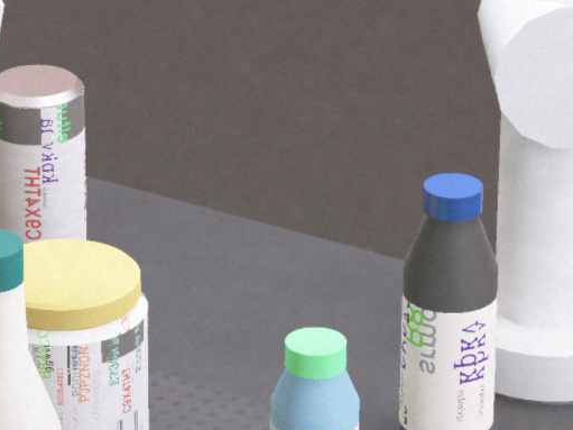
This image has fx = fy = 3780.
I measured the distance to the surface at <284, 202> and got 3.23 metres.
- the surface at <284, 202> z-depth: 3.23 metres.
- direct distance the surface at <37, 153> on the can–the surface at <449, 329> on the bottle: 0.23 metres.
